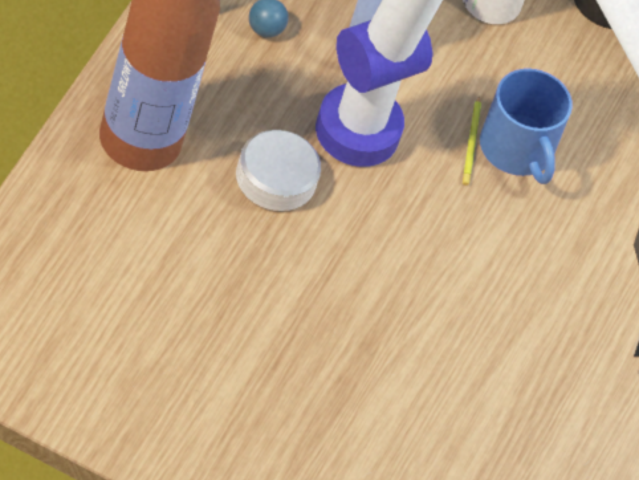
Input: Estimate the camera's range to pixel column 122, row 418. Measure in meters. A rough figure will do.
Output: 4.4 m
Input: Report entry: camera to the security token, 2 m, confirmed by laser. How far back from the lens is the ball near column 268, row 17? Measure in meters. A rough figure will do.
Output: 4.7 m
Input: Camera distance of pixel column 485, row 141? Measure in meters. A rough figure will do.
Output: 4.7 m
